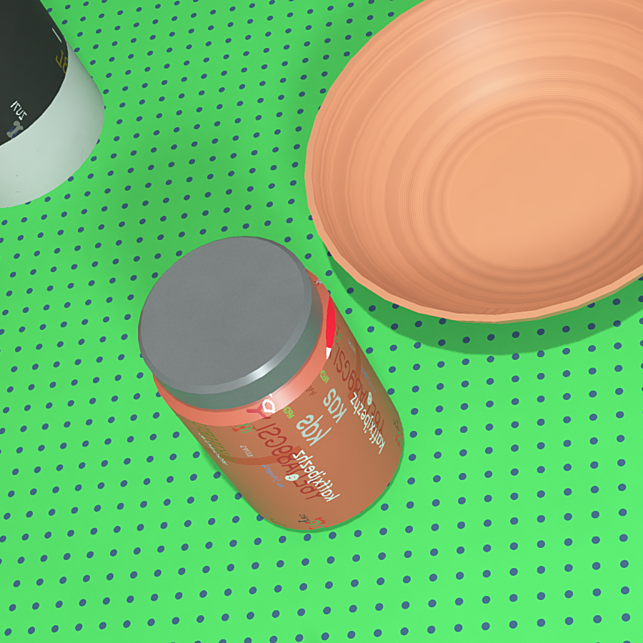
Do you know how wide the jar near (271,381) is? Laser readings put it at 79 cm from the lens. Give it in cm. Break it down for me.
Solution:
Distance: about 79.0 cm (your figure)
Edge pixels: (197, 441), (347, 325)
Size in the image = sqrt((347 - 197)^2 + (441 - 325)^2) = 190 px
Focal length: about 1630 px
Actual size = distance * size in the image / focal length = 79.0 * 190 / 1630 = 9.2 cm
